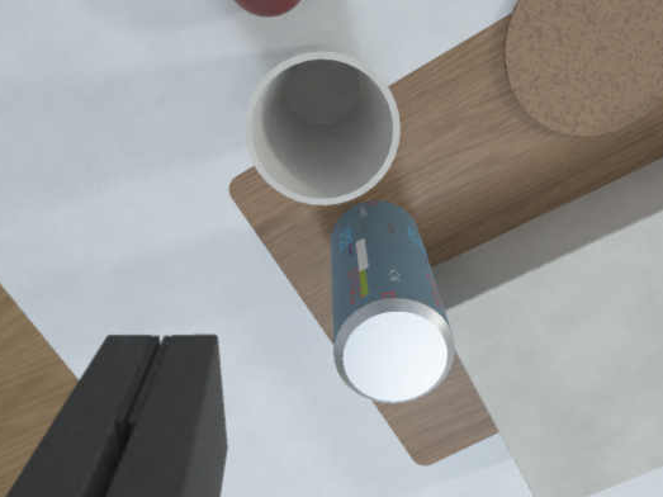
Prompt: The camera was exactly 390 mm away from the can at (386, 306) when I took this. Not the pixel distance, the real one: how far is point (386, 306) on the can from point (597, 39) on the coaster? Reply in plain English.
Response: It comes to 256 mm.

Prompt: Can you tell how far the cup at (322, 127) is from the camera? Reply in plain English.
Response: Depth: 512 mm.

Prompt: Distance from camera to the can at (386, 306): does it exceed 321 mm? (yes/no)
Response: yes

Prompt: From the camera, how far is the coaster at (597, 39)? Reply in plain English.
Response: It's 496 mm away.

